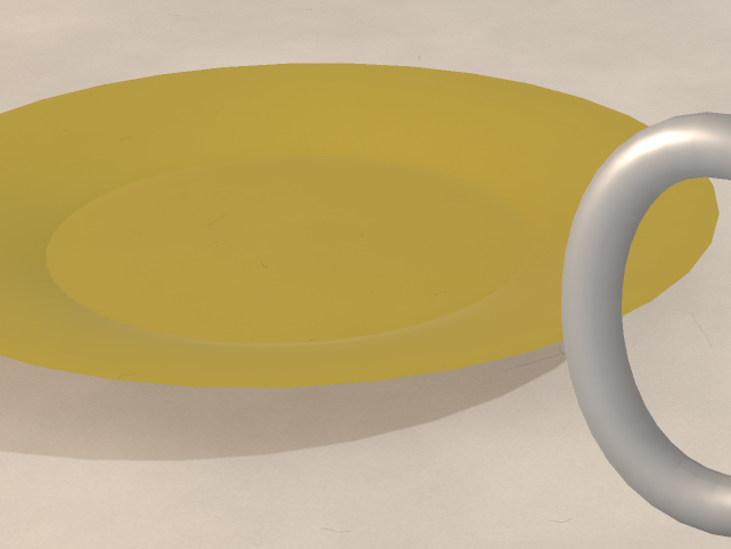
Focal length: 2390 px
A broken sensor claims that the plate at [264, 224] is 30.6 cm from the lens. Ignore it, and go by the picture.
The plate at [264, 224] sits 55.8 cm from the camera.
